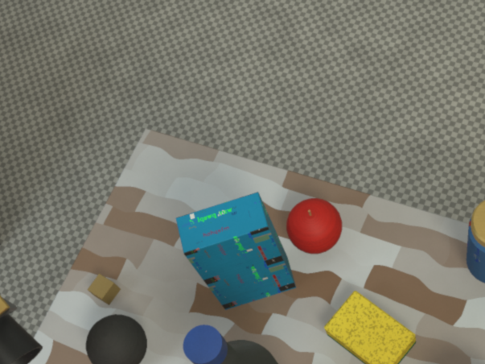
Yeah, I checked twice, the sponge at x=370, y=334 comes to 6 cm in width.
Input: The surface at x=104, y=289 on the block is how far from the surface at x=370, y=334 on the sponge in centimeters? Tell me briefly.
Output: Straight line: 33 cm.
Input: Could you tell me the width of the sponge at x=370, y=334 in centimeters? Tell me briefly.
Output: 6 cm
